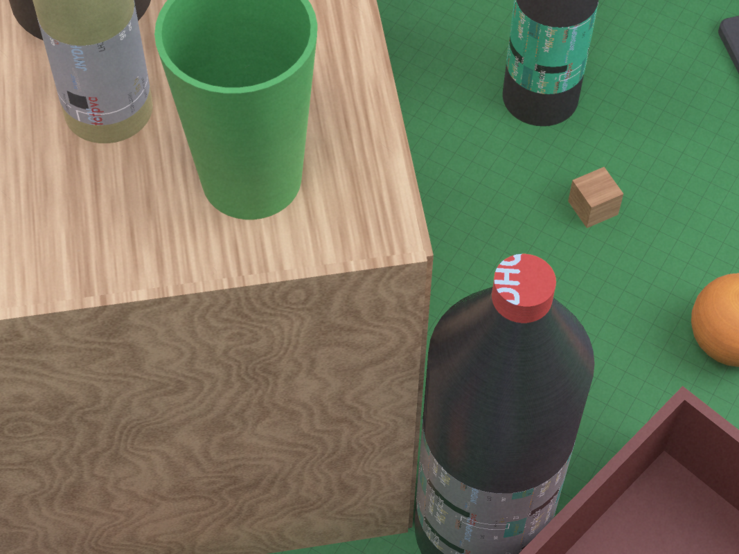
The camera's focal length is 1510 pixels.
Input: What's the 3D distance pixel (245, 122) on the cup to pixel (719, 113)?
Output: 24.8 in
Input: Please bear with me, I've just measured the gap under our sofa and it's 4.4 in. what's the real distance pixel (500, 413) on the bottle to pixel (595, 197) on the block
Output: 14.5 in
